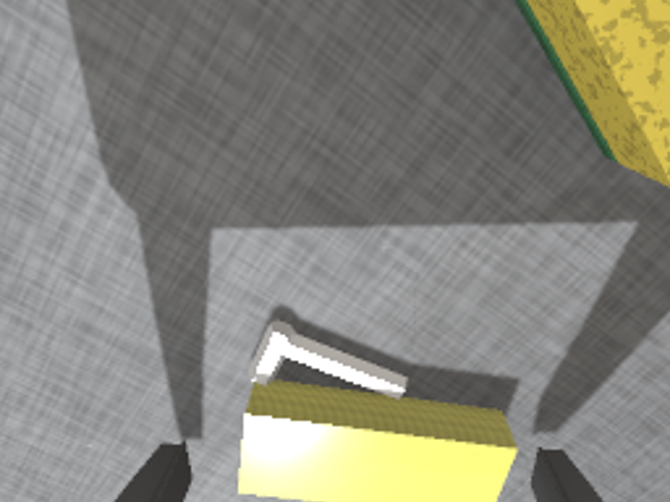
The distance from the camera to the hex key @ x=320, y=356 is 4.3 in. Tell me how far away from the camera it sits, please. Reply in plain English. Depth: 4.3 in.
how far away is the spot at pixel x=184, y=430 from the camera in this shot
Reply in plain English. It's 4.9 in away.
